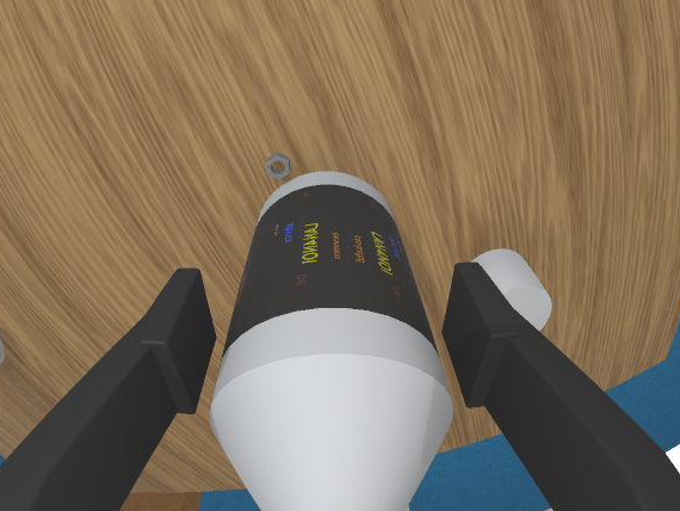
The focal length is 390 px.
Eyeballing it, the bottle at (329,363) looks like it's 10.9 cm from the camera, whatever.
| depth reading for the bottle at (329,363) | 8 cm |
